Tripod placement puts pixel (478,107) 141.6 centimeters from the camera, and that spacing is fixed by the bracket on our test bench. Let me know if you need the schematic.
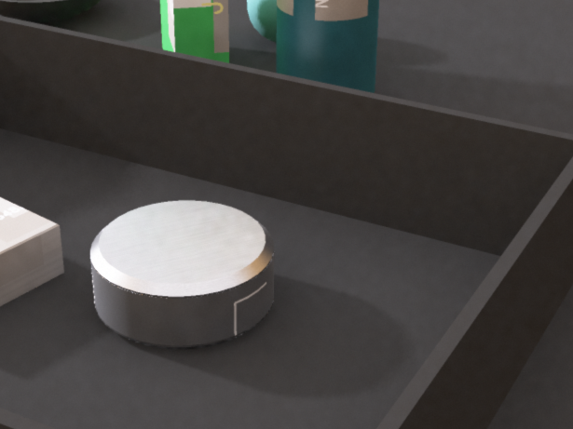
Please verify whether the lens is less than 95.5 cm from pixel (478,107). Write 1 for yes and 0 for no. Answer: 0
